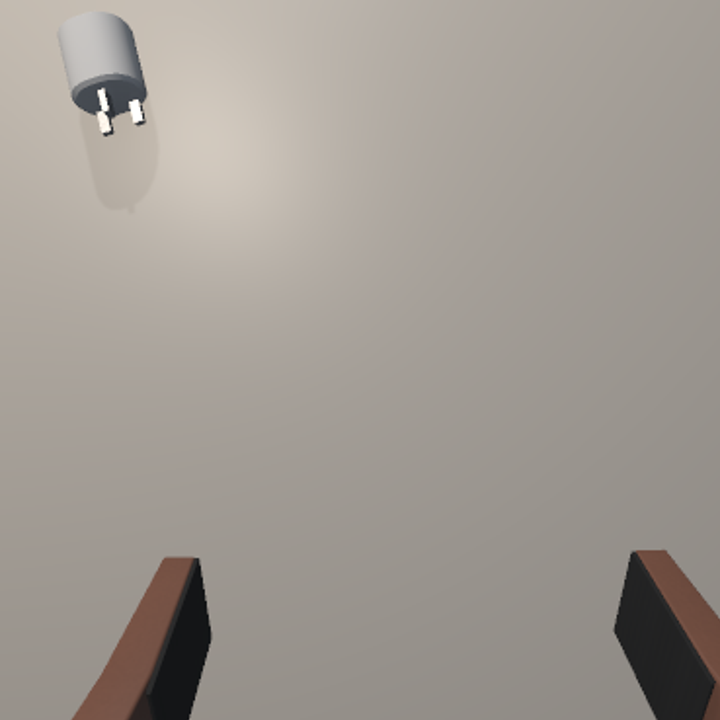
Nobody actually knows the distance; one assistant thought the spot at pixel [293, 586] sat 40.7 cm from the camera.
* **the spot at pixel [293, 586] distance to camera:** 35.6 cm
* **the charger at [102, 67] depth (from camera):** 36.4 cm
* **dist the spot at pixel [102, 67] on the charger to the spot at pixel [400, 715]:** 41.7 cm
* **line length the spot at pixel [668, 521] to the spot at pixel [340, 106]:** 31.6 cm
